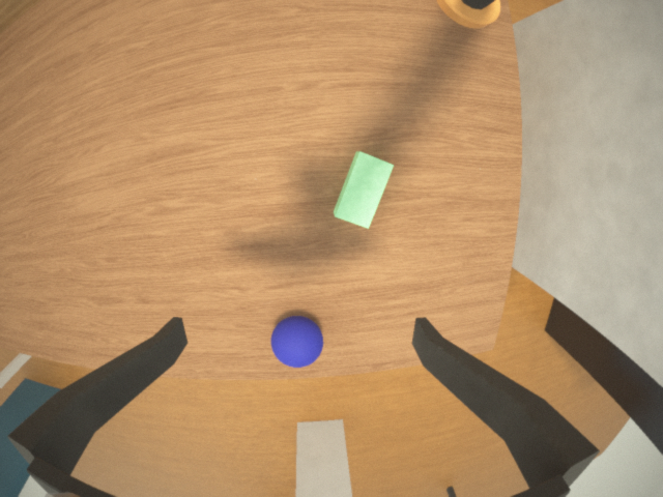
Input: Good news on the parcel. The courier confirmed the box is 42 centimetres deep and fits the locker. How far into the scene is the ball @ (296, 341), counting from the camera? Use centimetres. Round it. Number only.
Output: 33
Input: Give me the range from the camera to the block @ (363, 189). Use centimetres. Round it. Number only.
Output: 31
